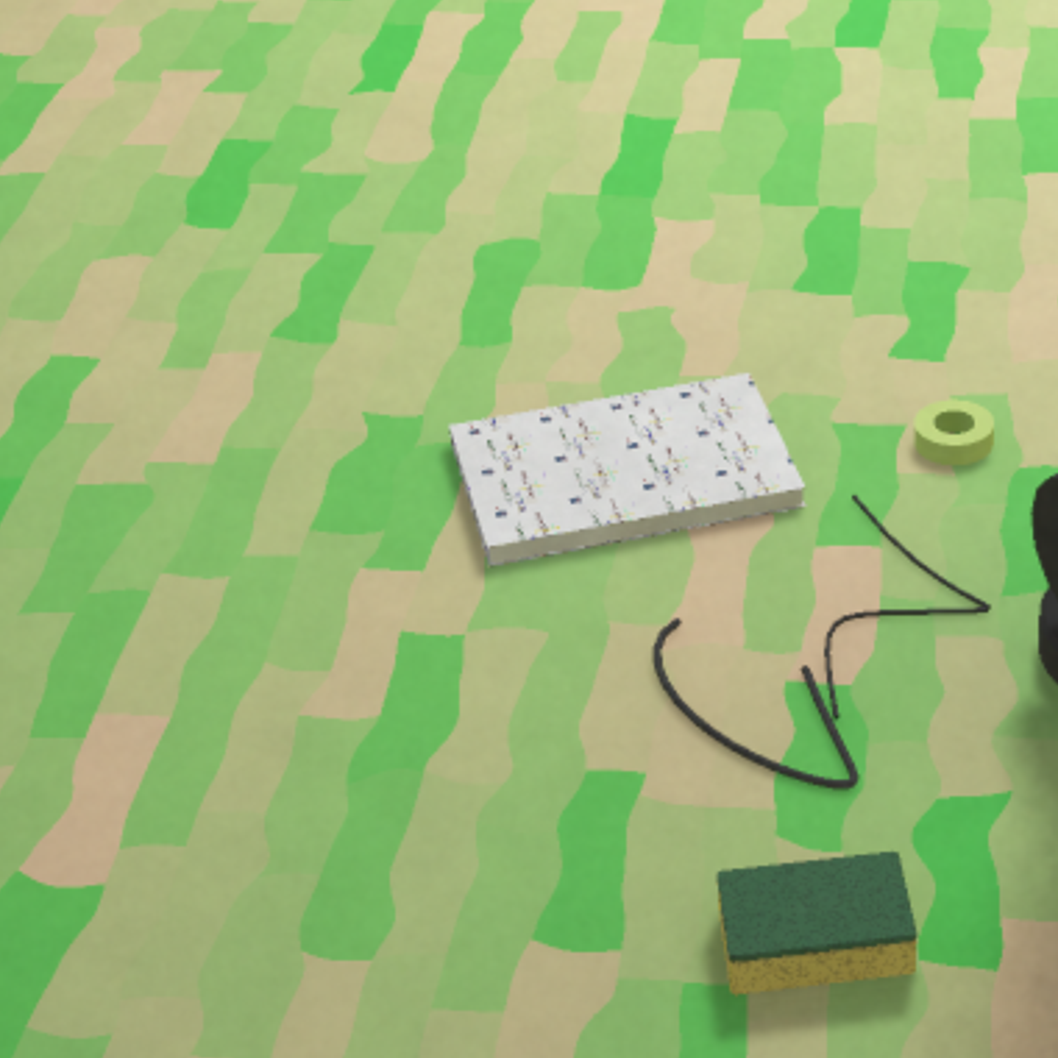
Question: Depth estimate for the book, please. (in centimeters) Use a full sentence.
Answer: The distance from the camera to the book is 187 centimeters.

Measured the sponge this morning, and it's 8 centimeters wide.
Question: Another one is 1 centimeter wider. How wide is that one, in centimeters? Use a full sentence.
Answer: Going by the figure you gave, it's 9 centimeters.

